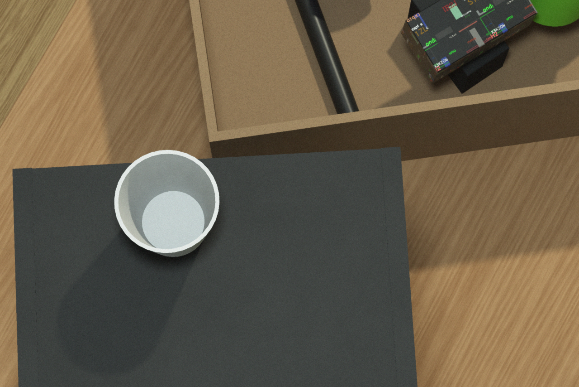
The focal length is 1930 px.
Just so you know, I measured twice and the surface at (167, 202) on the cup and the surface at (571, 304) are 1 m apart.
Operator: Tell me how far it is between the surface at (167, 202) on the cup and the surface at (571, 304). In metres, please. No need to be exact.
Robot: 1
